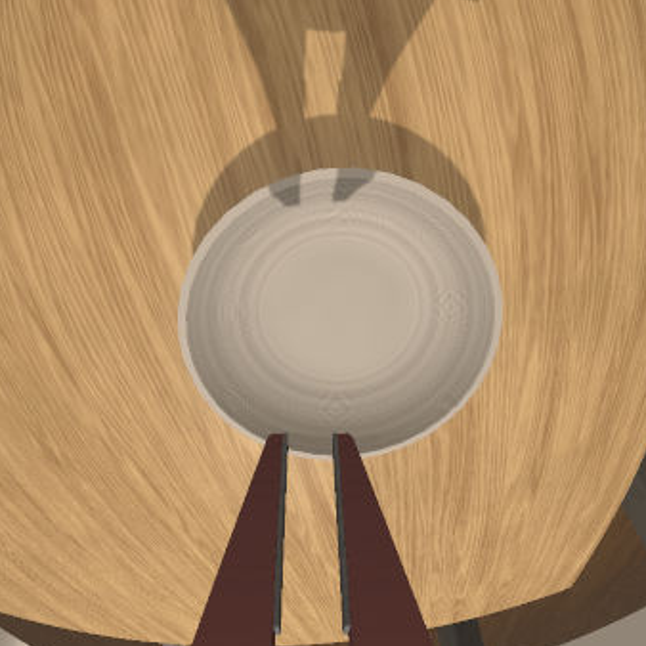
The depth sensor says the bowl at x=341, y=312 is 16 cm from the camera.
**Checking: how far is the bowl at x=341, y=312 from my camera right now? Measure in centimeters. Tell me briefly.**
16 centimetres.

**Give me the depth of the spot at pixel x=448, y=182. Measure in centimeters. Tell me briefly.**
It's 14.1 centimetres away.

